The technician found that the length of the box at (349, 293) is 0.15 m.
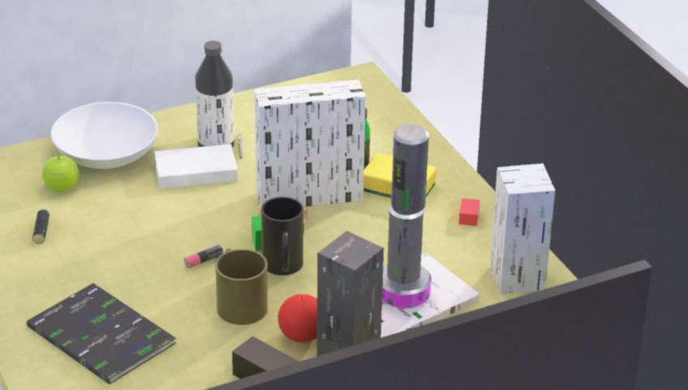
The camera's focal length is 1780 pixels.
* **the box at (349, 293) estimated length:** 0.15 m.
